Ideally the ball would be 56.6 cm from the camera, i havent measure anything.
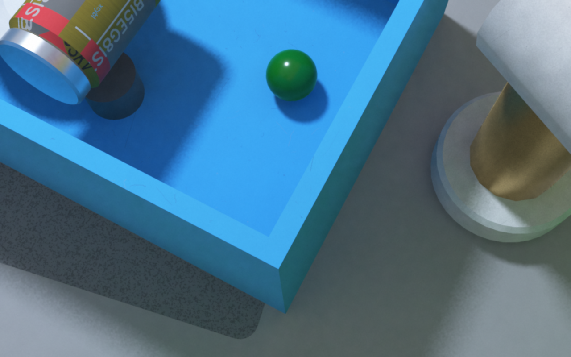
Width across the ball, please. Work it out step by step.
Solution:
Distance: about 57.9 cm
Edges: (266, 75), (316, 75)
Size in the image = 316 - 266 = 50 px
Focal length: about 710 px
Actual size = distance * size in the image / focal length = 57.9 * 50 / 710 = 4.1 cm
